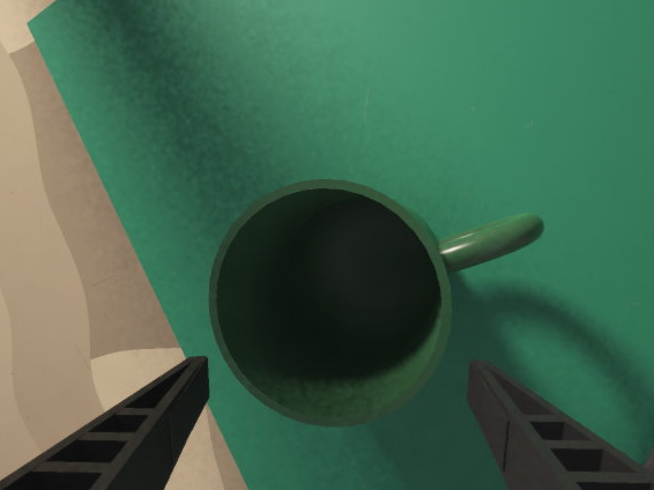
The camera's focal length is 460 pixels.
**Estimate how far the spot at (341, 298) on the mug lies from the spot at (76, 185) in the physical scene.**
165 mm

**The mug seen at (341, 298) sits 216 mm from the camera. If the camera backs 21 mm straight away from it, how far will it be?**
237 mm

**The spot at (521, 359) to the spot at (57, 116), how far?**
269 mm

